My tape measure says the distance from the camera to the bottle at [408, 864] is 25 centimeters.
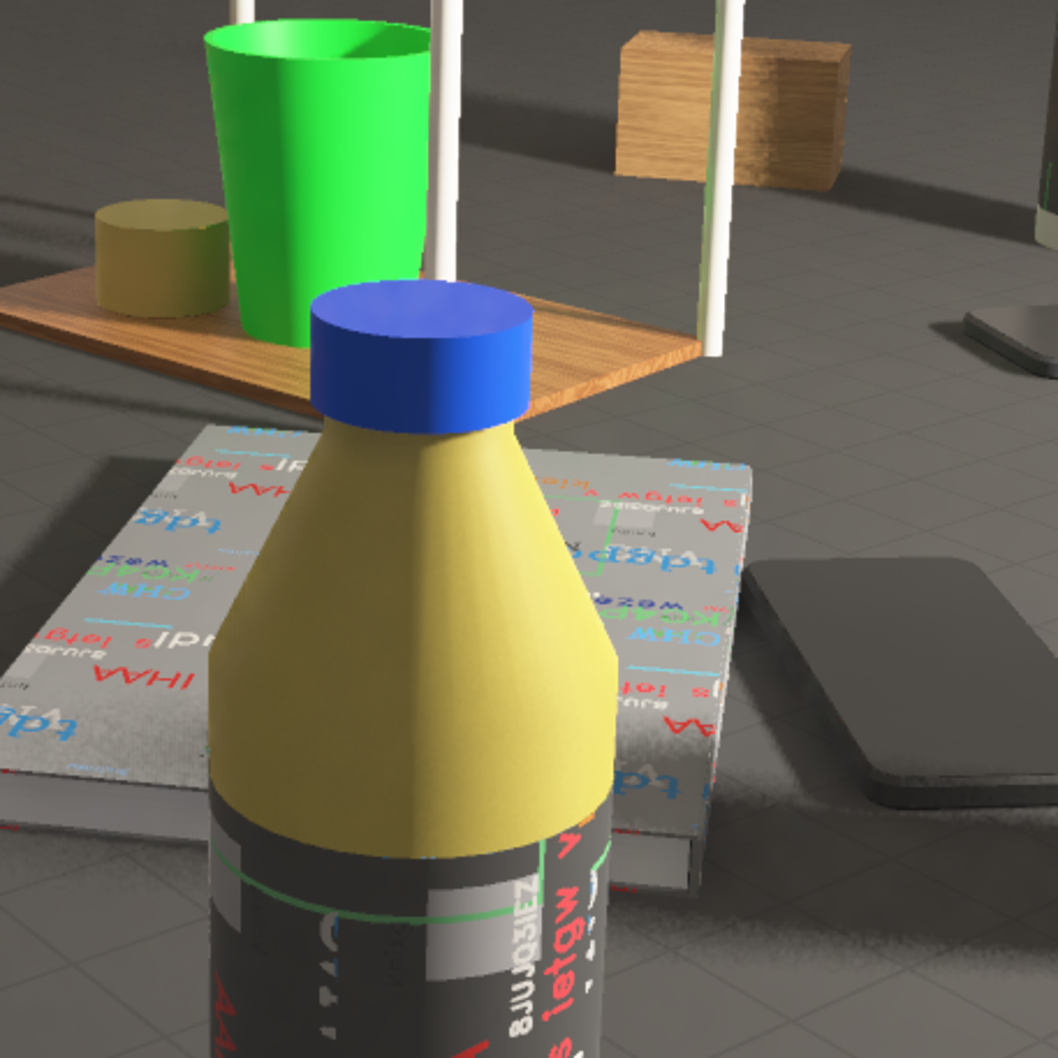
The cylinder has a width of 3.7 centimeters.
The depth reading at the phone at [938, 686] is 46.2 centimeters.
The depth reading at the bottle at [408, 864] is 25 centimeters.
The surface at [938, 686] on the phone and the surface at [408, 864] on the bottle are 23.4 centimeters apart.
